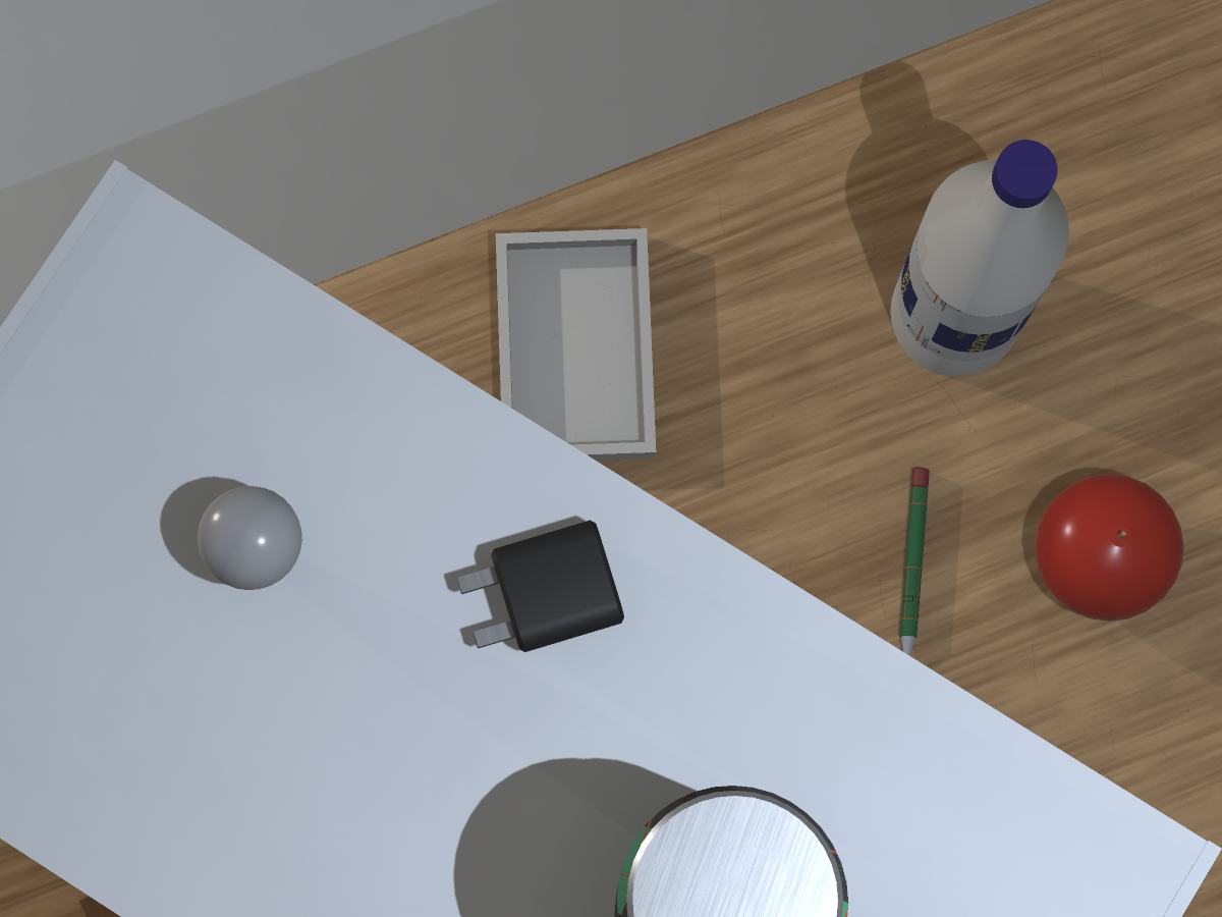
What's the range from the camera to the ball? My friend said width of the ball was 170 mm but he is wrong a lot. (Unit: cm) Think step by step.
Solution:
Real span: about 3.9 cm
Edges: (213, 574), (286, 501)
Span in pixels = sqrt((286 - 213)^2 + (574 - 501)^2) = 103 px
Focal length: about 3130 px
Depth = focal length * real span / span in pixels = 3130 * 3.9 / 103 = 118.5 cm
